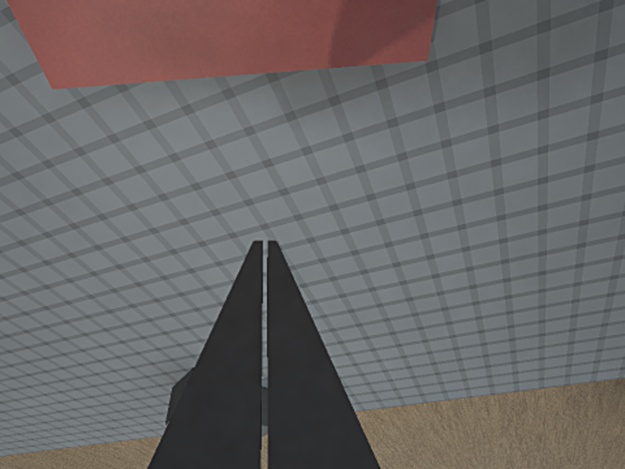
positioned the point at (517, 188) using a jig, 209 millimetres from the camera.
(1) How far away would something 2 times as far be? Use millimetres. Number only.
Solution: 418
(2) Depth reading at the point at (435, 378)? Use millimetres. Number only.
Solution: 358
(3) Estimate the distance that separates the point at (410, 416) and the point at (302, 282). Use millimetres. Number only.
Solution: 3407
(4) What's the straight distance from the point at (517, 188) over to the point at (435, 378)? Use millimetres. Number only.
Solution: 200
